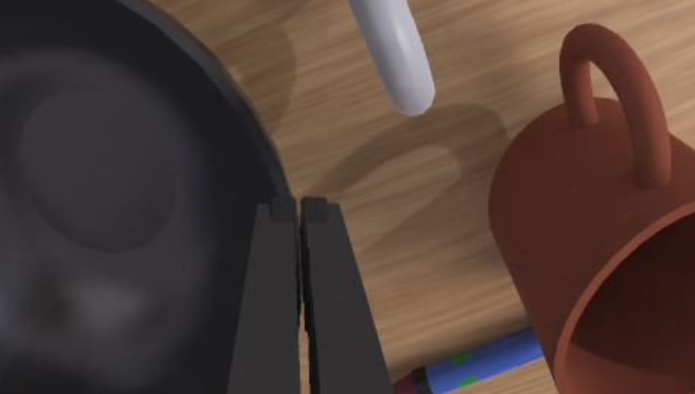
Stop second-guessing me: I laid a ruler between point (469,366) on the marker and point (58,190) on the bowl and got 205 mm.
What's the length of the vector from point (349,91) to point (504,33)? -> It comes to 63 mm.
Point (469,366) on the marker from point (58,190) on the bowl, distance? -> 205 mm
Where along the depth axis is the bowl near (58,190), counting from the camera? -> 210 mm.
